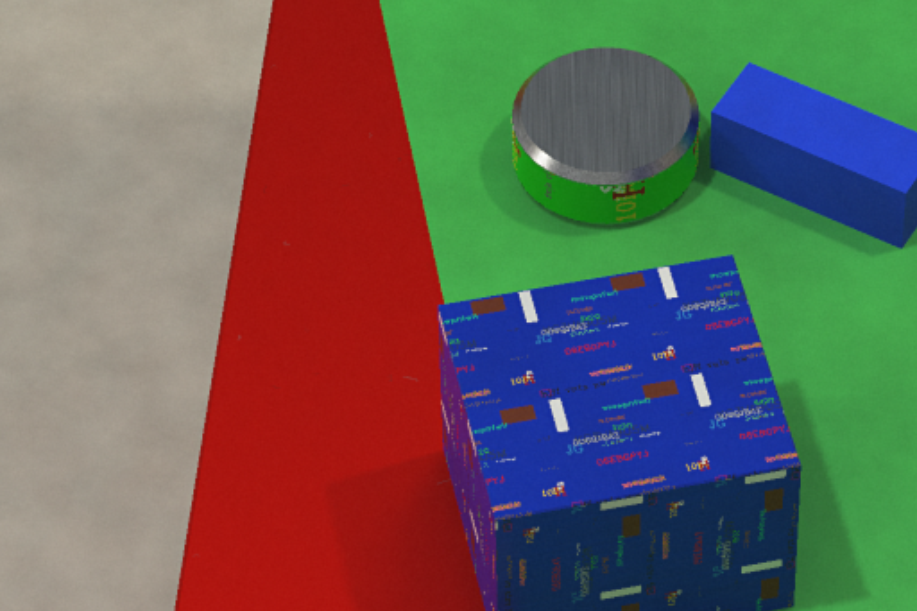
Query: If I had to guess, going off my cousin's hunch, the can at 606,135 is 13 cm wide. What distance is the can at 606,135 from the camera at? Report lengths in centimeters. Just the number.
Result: 212
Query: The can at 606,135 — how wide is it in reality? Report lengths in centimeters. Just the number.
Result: 8
